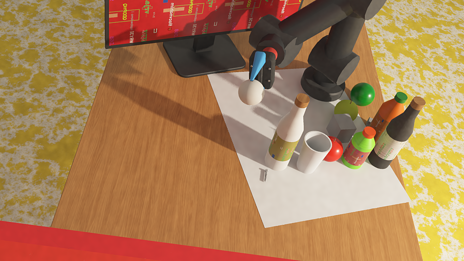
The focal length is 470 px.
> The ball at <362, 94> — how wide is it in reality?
6.7 centimeters
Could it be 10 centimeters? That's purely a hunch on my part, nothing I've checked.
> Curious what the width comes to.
6.7 centimeters
